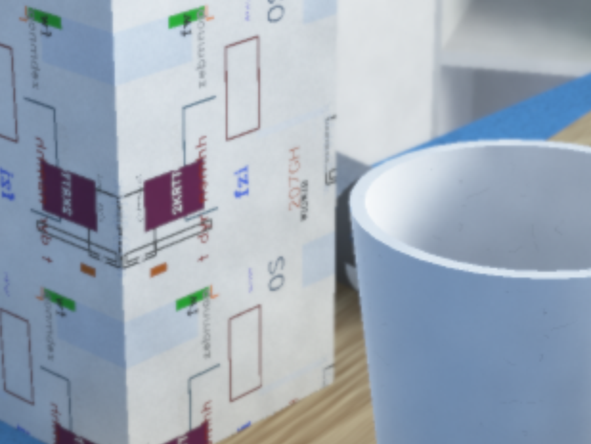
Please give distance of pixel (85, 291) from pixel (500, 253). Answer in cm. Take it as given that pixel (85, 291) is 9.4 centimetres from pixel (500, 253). I get 9.4 centimetres.
